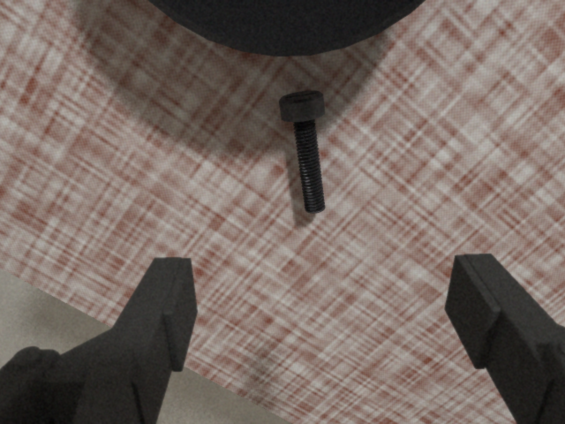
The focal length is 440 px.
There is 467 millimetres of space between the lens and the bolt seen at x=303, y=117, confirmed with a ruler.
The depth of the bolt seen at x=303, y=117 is 467 millimetres.
